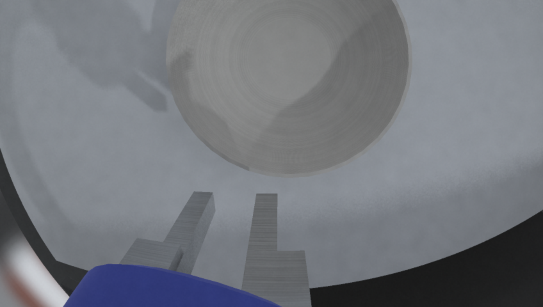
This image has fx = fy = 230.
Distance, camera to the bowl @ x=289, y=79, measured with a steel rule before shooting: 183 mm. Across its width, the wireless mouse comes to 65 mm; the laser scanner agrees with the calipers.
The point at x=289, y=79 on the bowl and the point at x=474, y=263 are 660 mm apart.
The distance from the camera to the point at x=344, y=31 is 160 mm.
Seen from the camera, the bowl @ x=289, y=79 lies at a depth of 183 mm.
